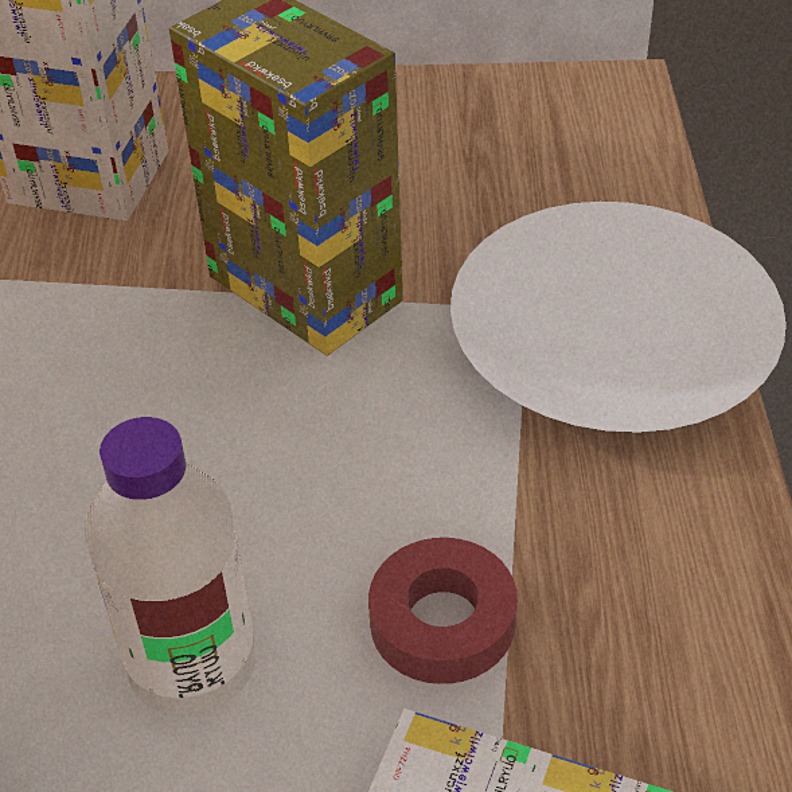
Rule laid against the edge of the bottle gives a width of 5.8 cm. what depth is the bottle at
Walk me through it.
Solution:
Physical size ≈ 5.8 cm (given)
Edge pixels: (100, 585), (237, 545)
Size in pixels = √((237 − 100)² + (585 − 545)²) = 143 px
Focal length ≈ 1400 px
Depth = focal length × physical size / size in pixels = 1400 × 5.8 / 143 = 56.8 cm
